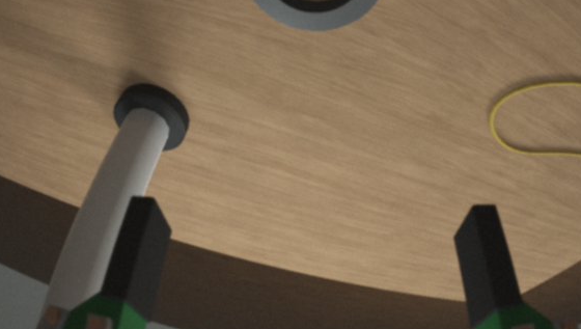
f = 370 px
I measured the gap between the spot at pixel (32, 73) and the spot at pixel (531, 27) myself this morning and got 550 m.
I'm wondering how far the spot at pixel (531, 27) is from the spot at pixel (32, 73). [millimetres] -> I think there's been a mix-up: it looks like 549 millimeters, not 550 m.
